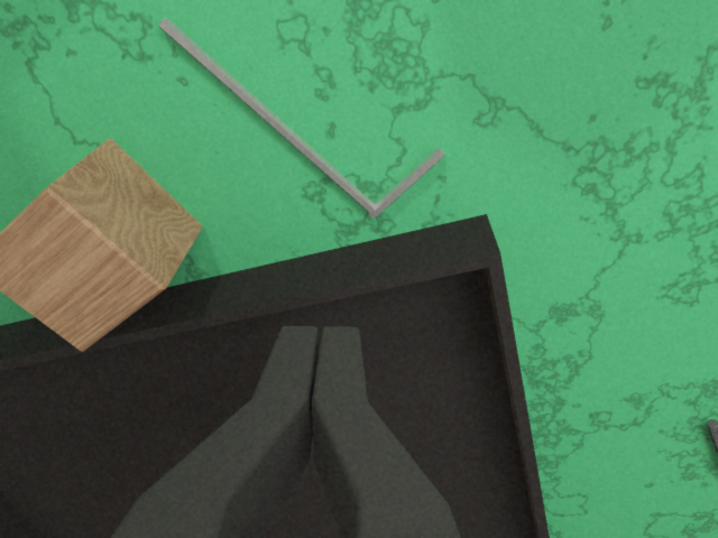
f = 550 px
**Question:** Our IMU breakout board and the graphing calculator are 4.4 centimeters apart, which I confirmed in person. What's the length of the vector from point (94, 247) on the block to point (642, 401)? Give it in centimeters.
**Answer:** Roughly 19.6 centimeters.

